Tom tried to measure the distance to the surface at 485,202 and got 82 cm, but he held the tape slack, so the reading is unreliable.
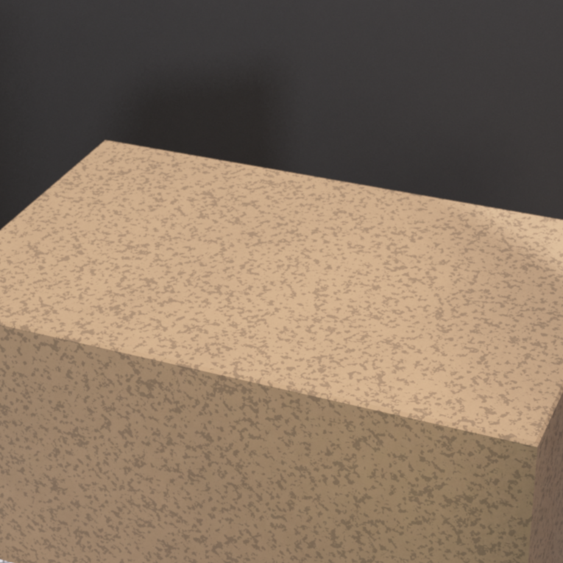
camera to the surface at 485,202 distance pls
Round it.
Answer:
~92 cm
